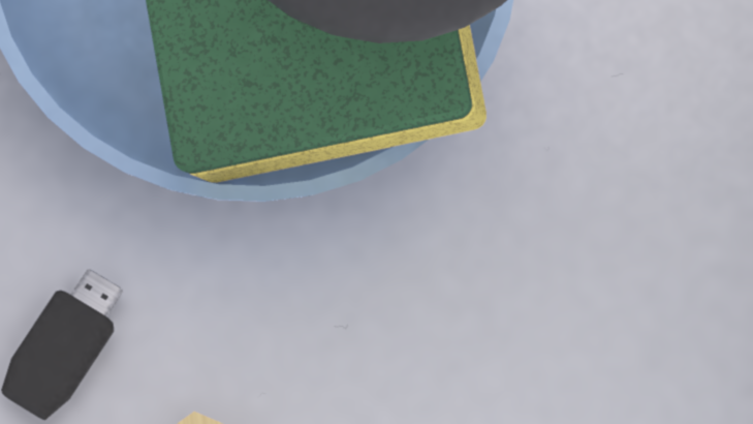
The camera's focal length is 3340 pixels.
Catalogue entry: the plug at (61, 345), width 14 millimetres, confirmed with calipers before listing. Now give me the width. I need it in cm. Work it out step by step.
Physical size: about 1.4 cm (as stated)
Answer: 1.4 cm
